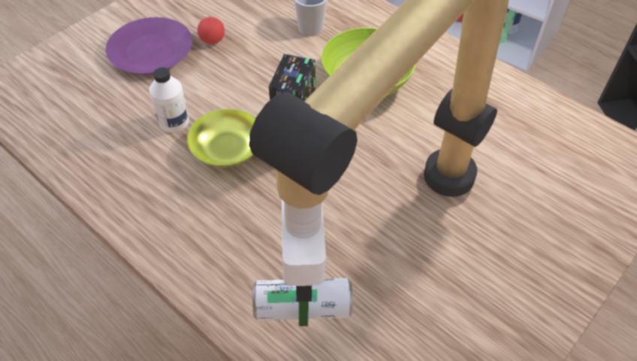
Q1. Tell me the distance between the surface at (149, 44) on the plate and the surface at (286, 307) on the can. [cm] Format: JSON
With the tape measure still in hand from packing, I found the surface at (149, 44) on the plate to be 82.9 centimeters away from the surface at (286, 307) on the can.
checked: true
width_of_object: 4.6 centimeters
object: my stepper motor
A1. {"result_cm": 82.9}

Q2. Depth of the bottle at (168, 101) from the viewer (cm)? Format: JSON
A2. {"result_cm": 119}

